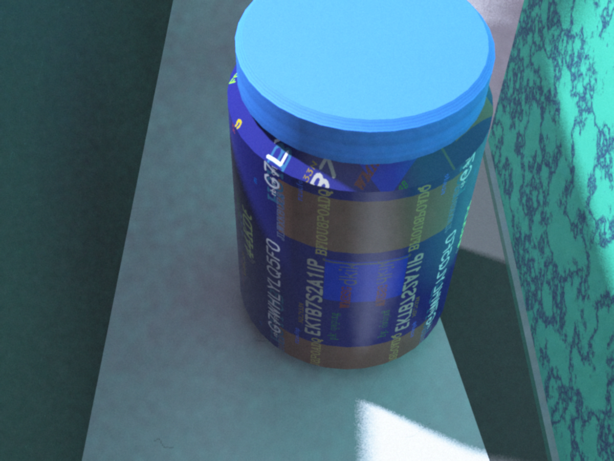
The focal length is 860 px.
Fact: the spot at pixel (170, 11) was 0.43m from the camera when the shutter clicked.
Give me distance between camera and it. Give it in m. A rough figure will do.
0.43

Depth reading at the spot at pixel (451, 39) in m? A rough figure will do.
0.23

